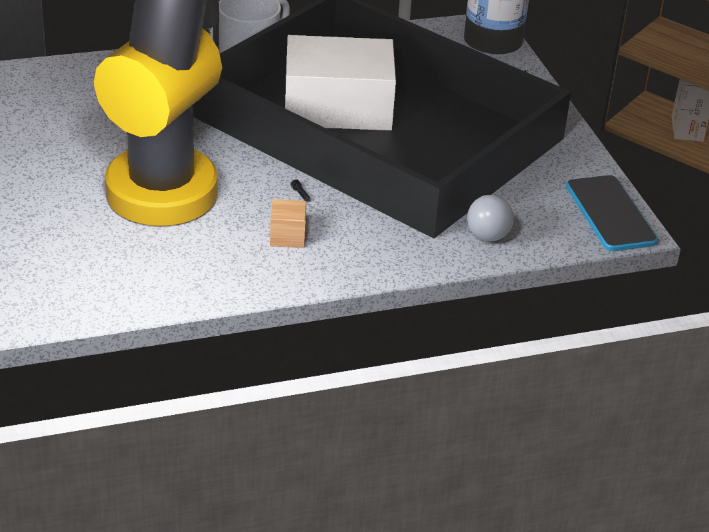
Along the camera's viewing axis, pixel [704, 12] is 13 feet out.
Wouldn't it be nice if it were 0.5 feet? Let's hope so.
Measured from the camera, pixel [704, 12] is 13 feet away.
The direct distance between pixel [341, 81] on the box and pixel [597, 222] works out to 1.3 feet.
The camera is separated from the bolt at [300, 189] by 6.3 feet.
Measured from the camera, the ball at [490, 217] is 6.1 feet away.
